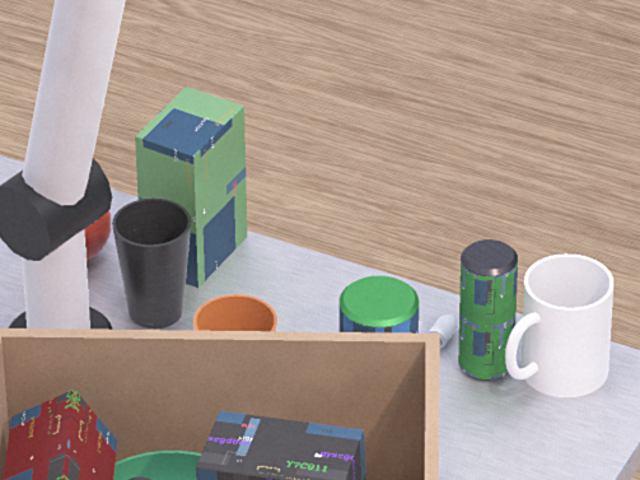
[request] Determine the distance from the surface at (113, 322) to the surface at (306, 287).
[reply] 0.19 metres
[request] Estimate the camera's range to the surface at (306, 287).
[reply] 3.45 metres
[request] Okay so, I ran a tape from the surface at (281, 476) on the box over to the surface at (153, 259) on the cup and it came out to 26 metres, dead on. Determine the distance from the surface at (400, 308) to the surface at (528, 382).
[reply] 0.16 metres
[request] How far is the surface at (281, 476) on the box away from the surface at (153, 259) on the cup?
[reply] 26 metres can't be right. It looks like about 0.43 metres.
